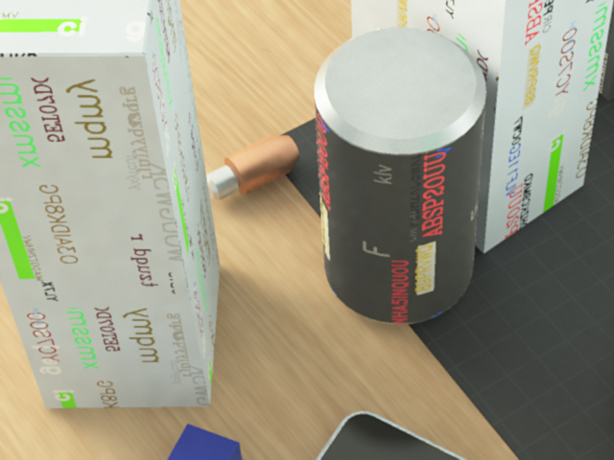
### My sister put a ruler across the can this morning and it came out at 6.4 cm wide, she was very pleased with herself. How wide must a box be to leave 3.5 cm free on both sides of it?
13.4 cm

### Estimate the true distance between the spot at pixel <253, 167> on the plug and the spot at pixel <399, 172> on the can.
13.7 cm

